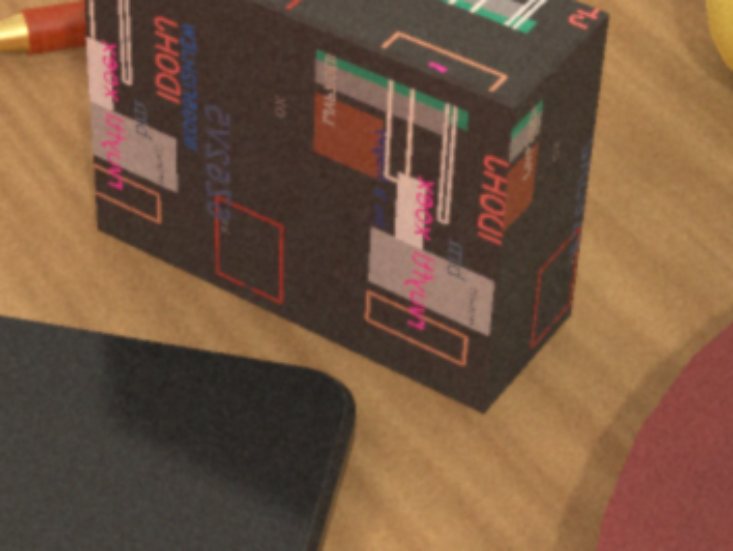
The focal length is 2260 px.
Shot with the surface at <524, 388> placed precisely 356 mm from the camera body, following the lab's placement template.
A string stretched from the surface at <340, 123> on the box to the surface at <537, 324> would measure 49 mm.
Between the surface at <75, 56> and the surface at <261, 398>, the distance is 103 mm.
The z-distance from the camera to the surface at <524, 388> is 356 mm.
